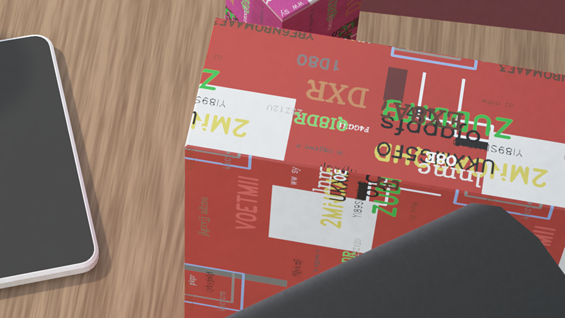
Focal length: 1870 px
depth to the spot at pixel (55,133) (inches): 37.8
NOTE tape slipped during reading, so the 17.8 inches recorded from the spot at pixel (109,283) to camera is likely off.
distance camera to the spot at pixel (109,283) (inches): 36.3
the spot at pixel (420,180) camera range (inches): 28
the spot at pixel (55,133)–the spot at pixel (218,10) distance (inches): 4.8
